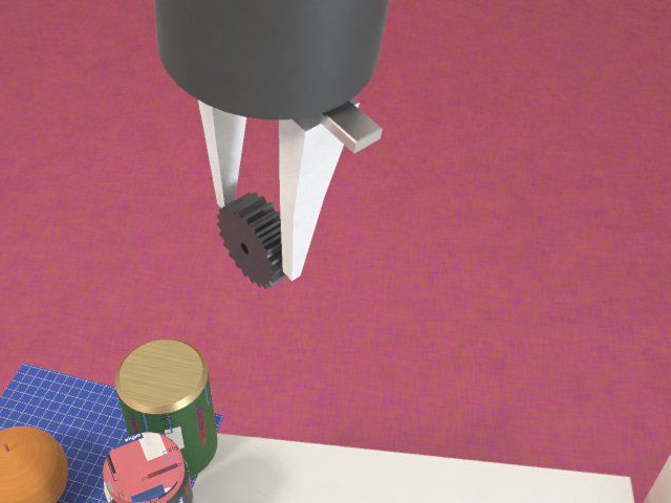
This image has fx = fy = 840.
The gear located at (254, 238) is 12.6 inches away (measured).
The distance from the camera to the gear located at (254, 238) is 12.6 inches.
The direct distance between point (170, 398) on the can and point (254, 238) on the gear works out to 9.3 inches.
